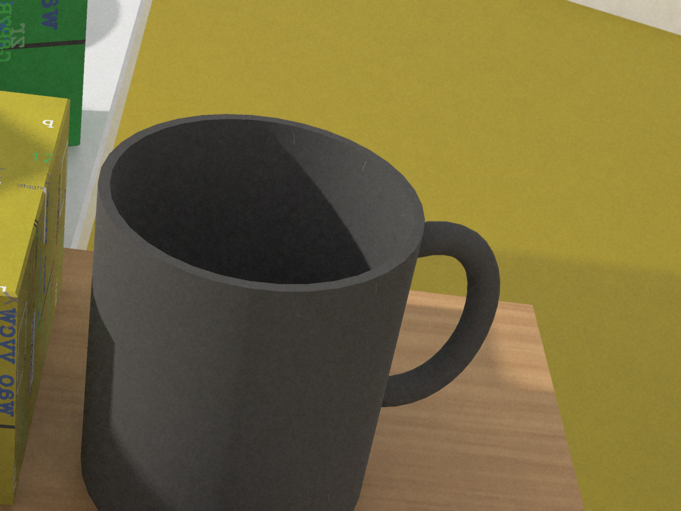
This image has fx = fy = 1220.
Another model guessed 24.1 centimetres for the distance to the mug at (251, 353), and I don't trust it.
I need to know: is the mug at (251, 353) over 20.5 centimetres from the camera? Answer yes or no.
Yes
